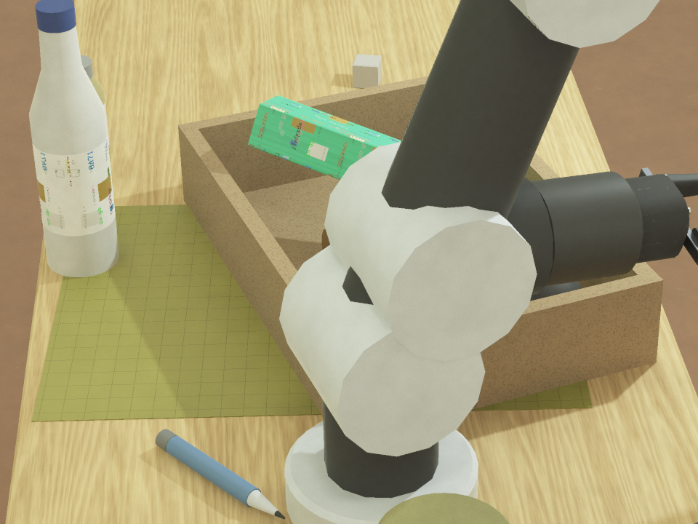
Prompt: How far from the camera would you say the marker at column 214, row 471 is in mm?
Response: 1292

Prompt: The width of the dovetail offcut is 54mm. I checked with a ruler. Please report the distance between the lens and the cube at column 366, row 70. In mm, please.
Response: 1801

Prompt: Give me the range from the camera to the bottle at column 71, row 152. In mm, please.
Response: 1469

